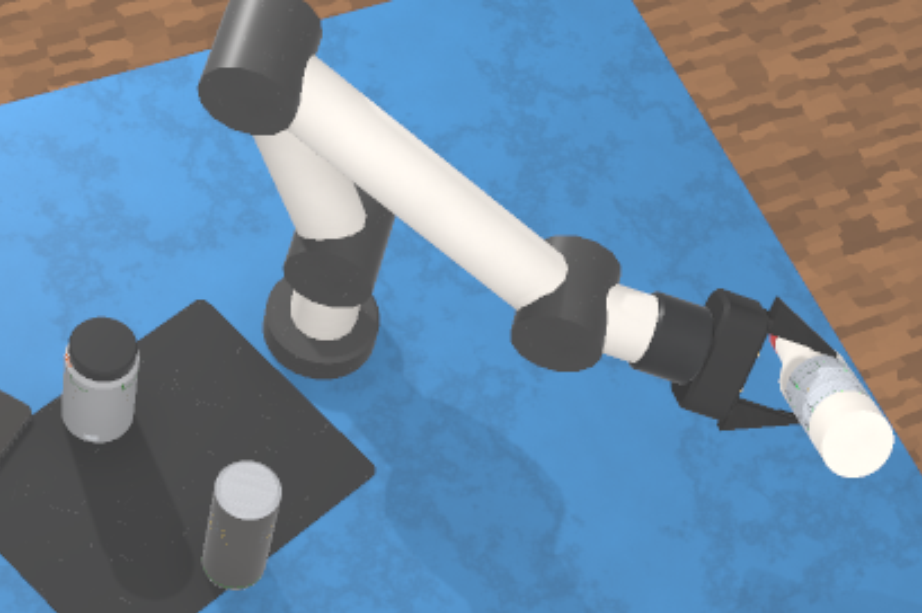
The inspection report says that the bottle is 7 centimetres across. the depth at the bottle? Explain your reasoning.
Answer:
True size = 7.0 cm (your figure)
Opposite edges: (799, 418), (857, 380)
Apparent size = √((857 − 799)² + (418 − 380)²) = 69 px
Focal length ≈ 2440 px
Depth = focal length × true size / apparent size = 2440 × 7.0 / 69 = 247.5 cm
